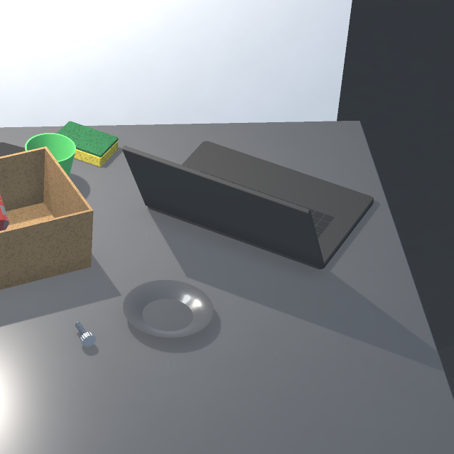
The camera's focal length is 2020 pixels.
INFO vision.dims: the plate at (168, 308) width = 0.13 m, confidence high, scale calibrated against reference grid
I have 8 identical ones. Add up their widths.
1.04 m
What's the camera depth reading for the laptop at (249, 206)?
2.92 m
